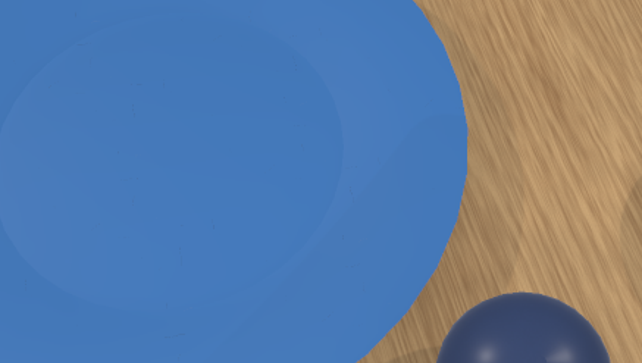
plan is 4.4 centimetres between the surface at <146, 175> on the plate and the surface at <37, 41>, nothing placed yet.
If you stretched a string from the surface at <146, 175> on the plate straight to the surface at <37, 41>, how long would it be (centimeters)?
9
